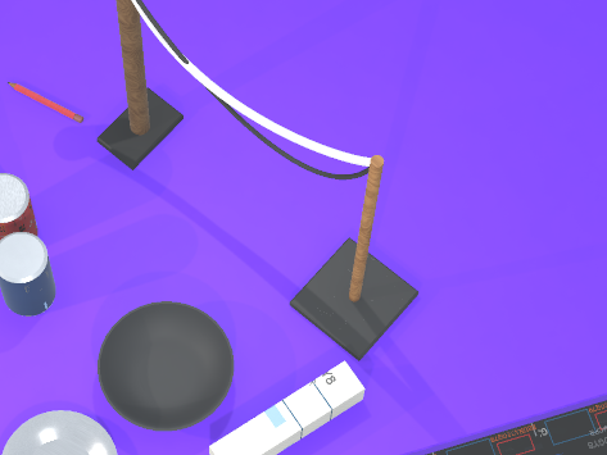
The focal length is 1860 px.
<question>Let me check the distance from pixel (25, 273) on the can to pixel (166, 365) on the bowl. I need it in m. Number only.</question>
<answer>0.22</answer>
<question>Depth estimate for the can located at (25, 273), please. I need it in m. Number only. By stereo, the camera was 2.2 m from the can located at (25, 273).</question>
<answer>2.2</answer>
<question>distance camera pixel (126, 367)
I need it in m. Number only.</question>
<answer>2.28</answer>
